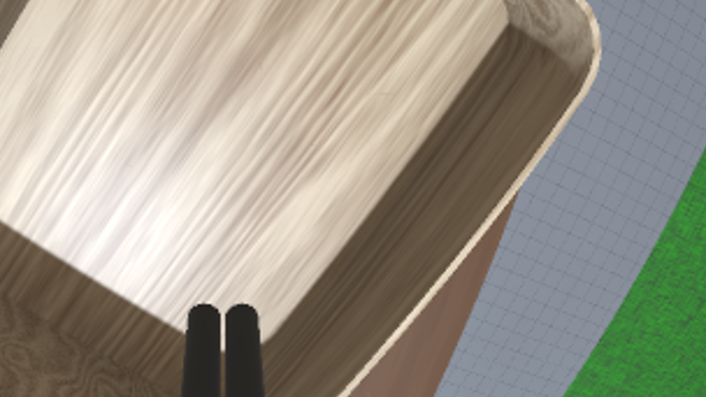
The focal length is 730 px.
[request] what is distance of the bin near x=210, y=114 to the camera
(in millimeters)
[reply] Approximately 305 millimeters.
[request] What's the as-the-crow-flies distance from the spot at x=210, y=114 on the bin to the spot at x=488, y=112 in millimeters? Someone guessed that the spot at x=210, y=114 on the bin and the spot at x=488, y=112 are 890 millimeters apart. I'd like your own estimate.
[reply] I'd say 117 millimeters.
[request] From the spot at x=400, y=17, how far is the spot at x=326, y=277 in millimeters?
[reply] approx 123 millimeters
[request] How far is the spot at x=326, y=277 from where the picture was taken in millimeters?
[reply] Somewhere near 341 millimeters.
